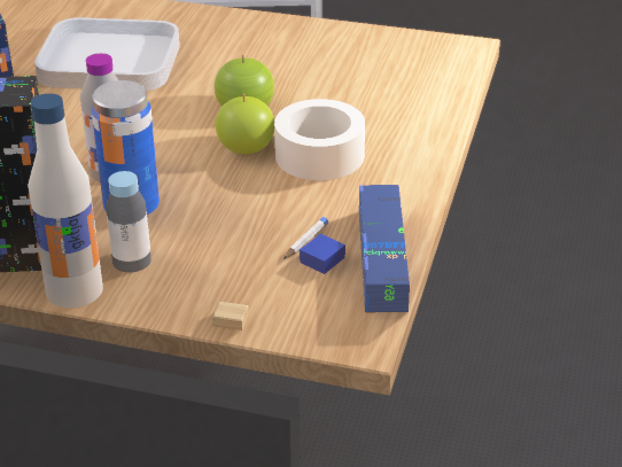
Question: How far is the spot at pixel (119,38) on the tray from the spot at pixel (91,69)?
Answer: ~378 millimeters.

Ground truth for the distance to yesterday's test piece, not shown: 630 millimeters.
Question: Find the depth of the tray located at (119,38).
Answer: ~1795 millimeters.

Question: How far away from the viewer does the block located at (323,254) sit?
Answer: ~1362 millimeters.

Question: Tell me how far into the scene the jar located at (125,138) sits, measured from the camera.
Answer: ~1374 millimeters.

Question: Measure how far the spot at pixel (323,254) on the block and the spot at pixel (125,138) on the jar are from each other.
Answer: ~248 millimeters.

